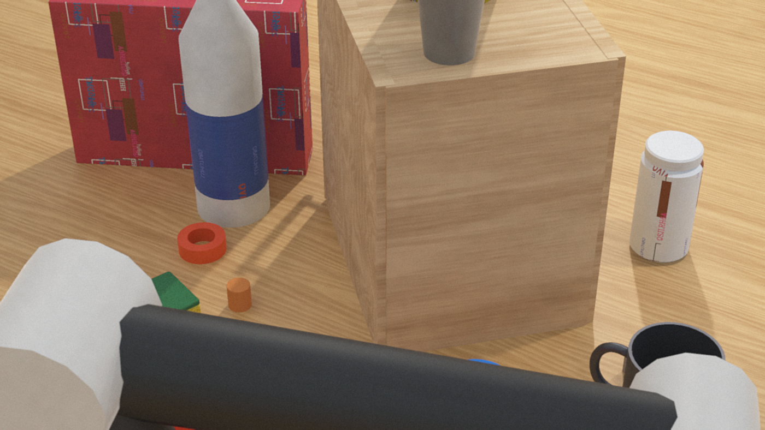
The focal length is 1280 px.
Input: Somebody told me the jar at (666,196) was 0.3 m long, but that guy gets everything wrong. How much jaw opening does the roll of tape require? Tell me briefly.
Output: Maybe 0.05 m.
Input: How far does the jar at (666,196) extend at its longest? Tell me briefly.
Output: 0.15 m, roughly.
